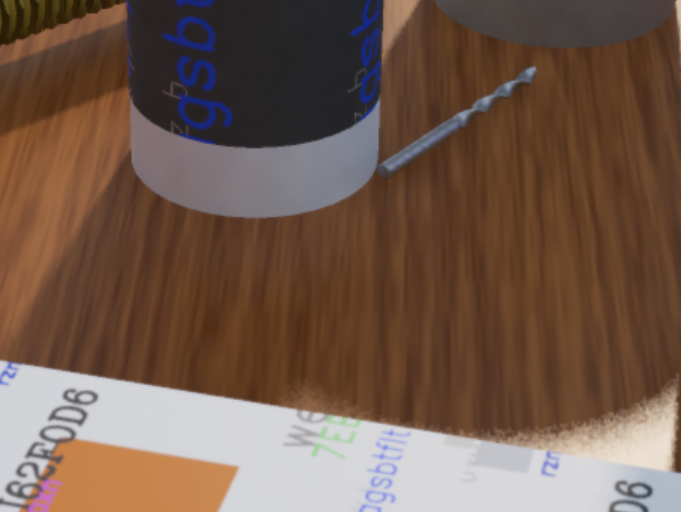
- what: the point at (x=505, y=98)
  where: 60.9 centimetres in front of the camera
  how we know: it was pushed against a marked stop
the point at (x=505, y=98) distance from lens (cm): 60.9
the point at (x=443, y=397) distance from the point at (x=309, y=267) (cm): 5.9
